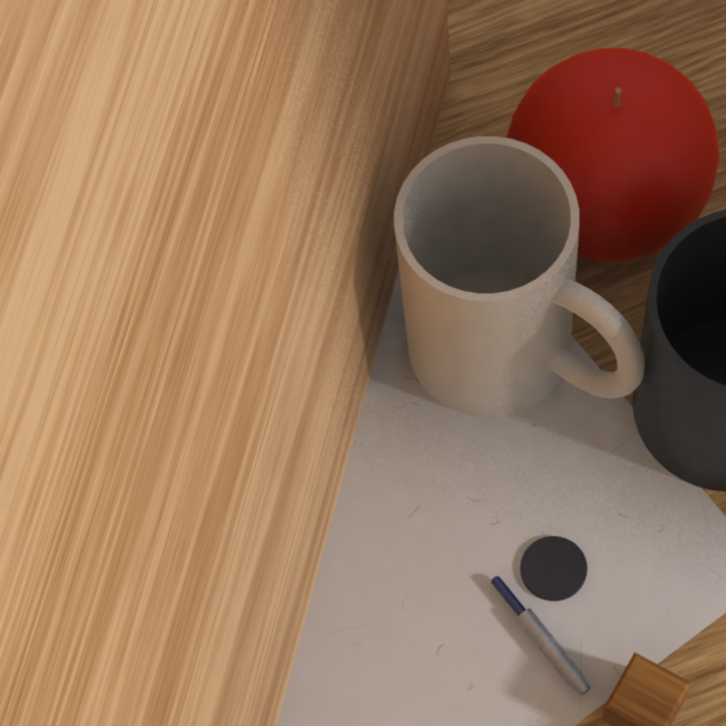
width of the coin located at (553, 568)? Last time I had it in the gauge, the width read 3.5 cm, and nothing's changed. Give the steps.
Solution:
Real size = 3.5 cm (from the question)
Answer: 3.5 cm
